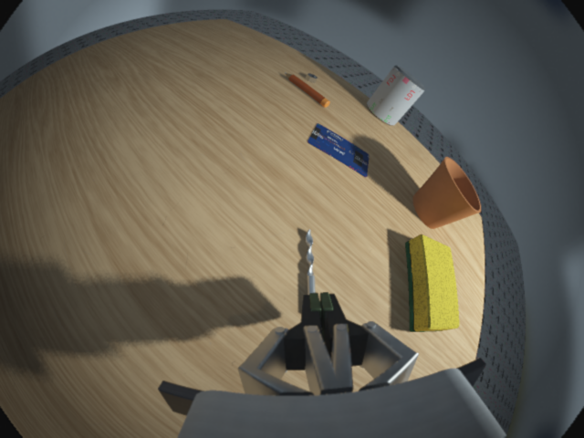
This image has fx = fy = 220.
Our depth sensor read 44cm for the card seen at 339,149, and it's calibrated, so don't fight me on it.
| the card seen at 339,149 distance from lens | 44cm. |
